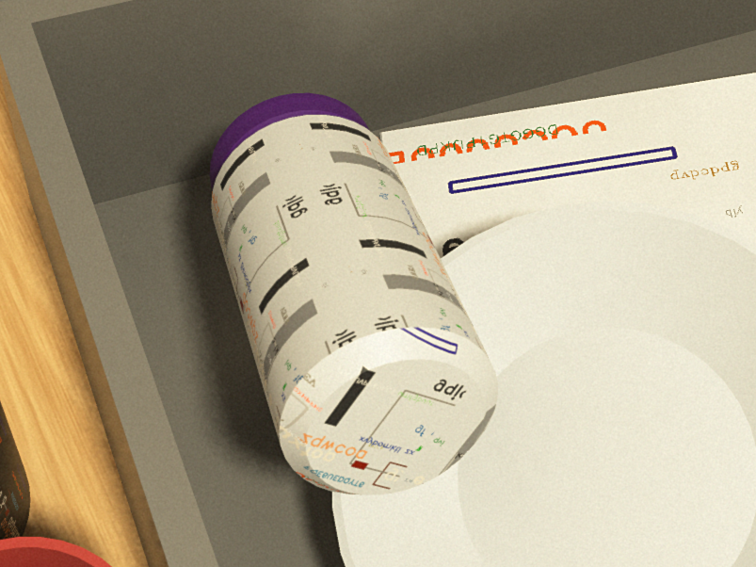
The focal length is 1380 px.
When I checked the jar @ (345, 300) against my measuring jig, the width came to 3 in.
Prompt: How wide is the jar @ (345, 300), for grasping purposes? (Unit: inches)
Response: 3 in

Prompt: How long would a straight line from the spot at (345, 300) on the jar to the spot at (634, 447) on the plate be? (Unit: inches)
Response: 6.1 in

